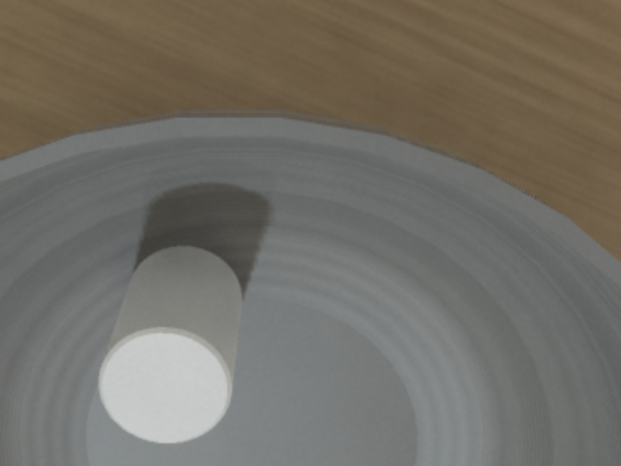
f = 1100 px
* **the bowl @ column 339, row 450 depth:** 25 cm.
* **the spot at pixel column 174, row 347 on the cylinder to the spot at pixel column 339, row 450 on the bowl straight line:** 7 cm.
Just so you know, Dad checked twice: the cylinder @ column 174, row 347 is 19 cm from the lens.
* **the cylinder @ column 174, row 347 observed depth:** 19 cm.
